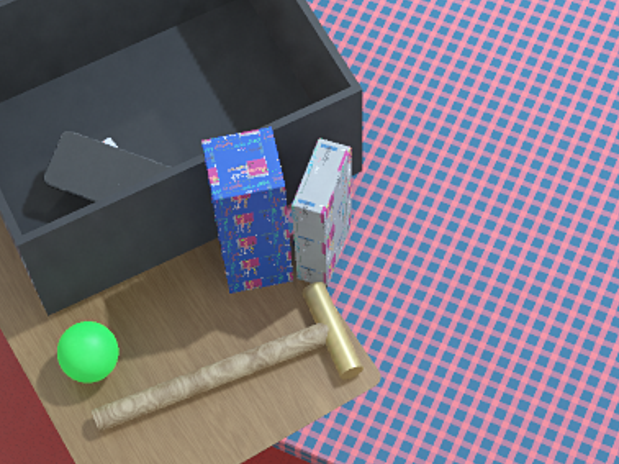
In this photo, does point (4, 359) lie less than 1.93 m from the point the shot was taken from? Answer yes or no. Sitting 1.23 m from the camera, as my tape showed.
yes
